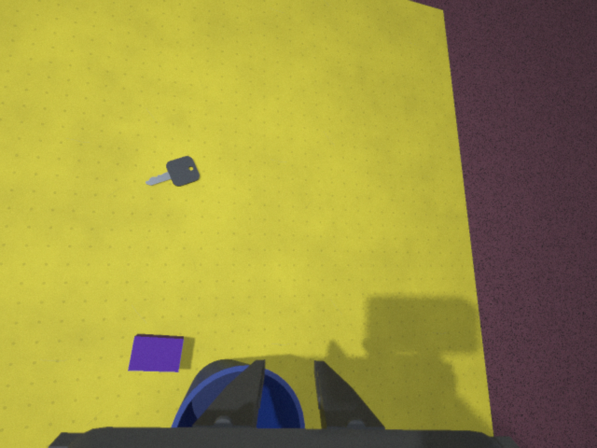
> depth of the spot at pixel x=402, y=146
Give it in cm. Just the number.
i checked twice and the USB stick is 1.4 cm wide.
38.7
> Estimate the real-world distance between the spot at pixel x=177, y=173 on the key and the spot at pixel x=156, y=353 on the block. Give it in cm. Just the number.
14.8
